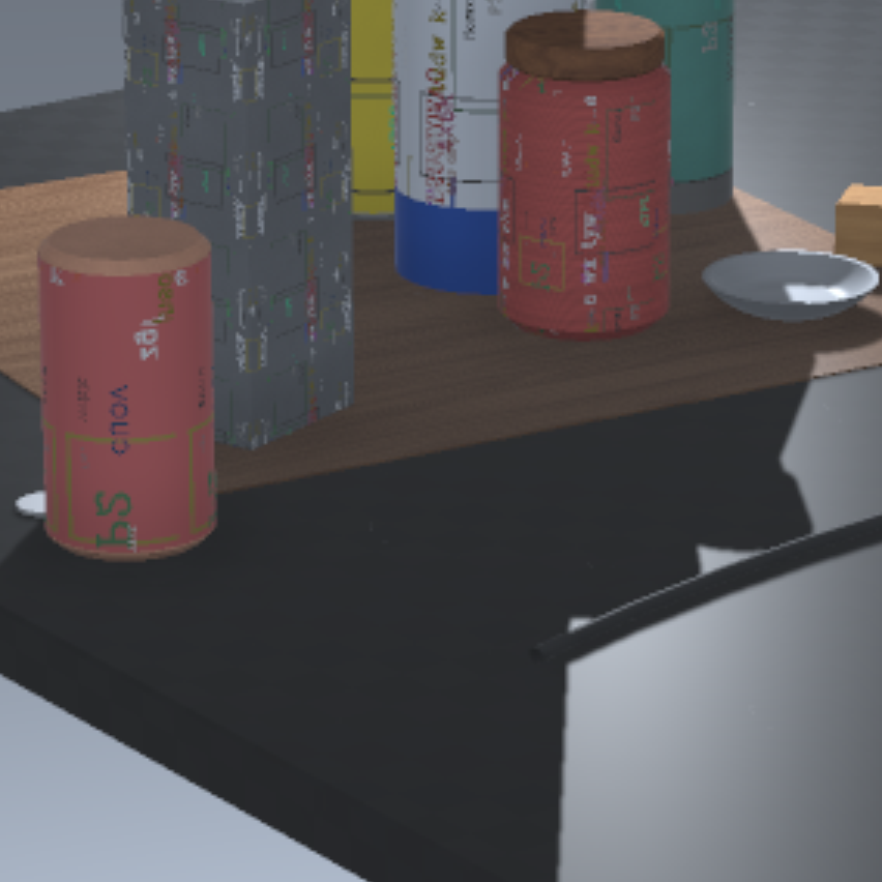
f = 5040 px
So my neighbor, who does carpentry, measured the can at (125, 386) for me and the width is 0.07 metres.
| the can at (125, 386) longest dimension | 0.14 metres. |
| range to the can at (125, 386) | 2.08 metres. |
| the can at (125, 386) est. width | 0.07 metres. |
